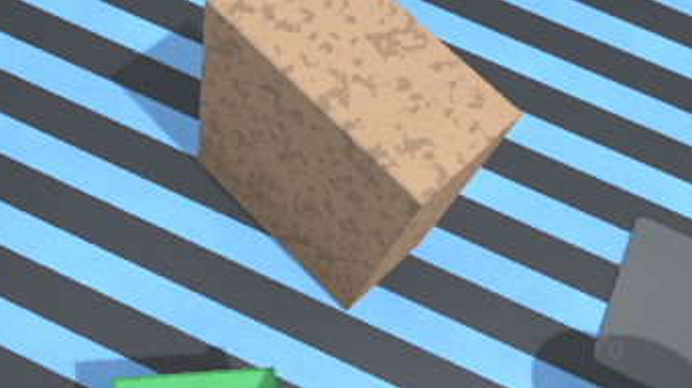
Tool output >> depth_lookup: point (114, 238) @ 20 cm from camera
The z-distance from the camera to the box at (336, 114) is 14.7 cm.
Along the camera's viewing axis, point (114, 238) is 20 cm out.
